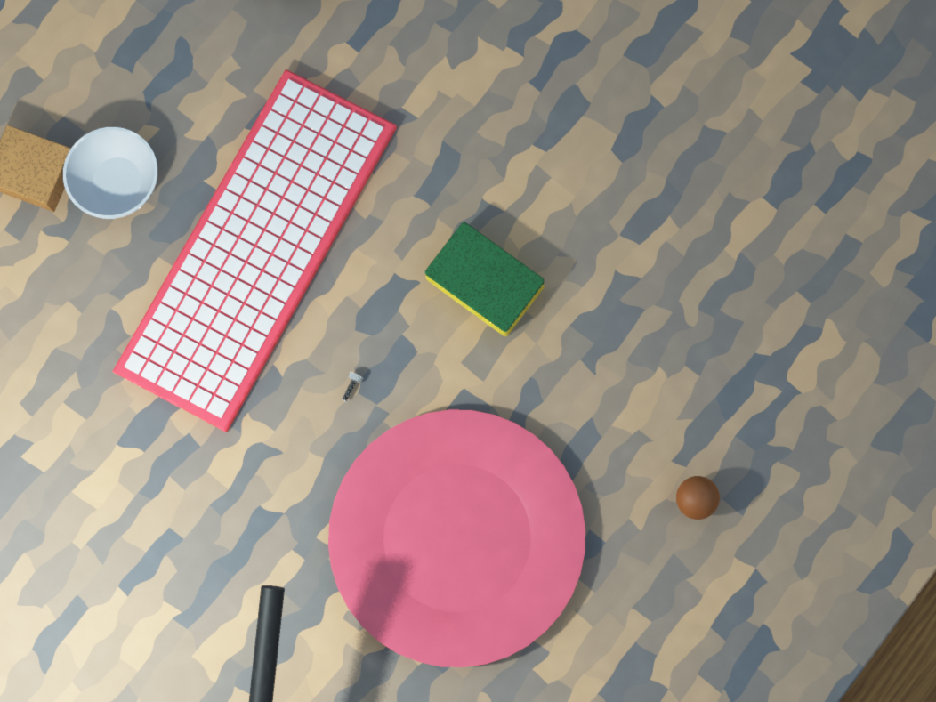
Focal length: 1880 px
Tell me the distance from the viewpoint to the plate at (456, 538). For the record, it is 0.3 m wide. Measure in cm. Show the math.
Actual size ~ 30.0 cm (as stated)
Opposite edges: (328, 538), (585, 538)
Apparent size = 585 - 328 = 257 px
Distance = focal length * actual size / apparent size = 1880 * 30.0 / 257 = 219.5 cm
